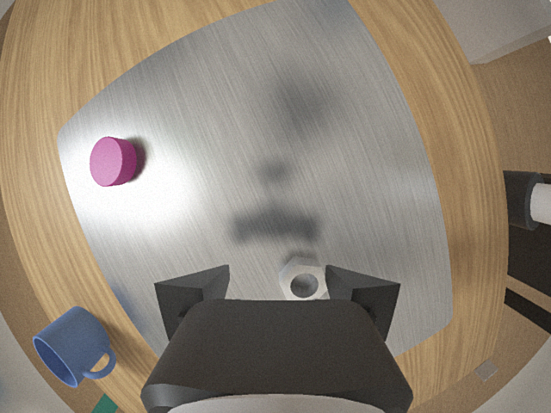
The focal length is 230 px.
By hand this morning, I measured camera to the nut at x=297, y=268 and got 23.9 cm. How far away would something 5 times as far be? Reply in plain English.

That comes to 119.5 cm.

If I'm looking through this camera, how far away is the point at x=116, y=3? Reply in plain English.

The point at x=116, y=3 is at a depth of 20.7 cm.

